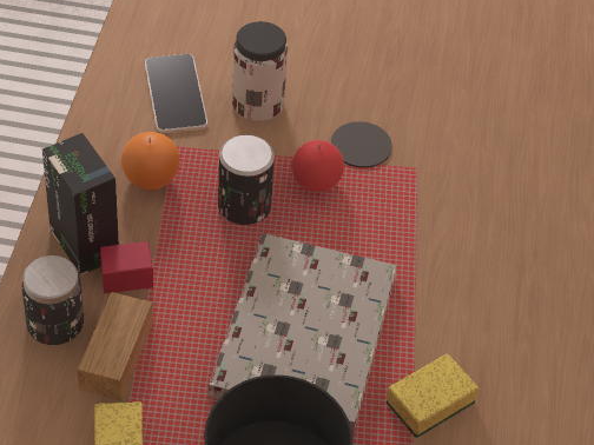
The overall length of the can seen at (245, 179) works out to 0.4 feet.
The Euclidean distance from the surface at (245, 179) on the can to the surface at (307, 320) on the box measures 0.7 feet.
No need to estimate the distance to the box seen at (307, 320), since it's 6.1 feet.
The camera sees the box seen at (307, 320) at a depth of 6.1 feet.
